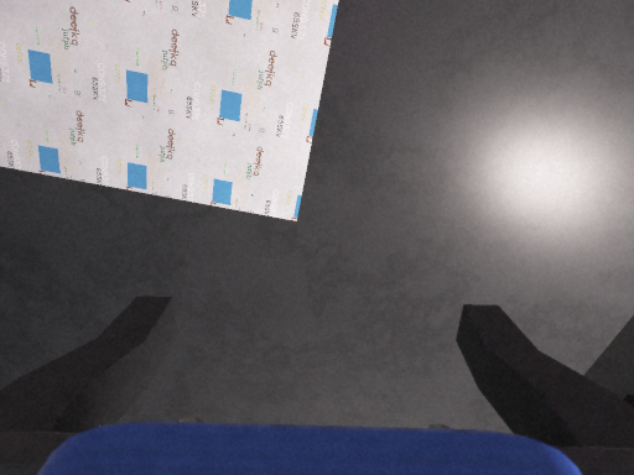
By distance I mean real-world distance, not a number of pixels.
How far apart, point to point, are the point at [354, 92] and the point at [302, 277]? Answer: 18.3 centimeters
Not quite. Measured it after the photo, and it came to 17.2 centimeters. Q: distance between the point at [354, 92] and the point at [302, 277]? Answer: 17.2 centimeters
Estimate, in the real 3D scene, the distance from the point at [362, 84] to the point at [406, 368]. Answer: 29.1 centimeters
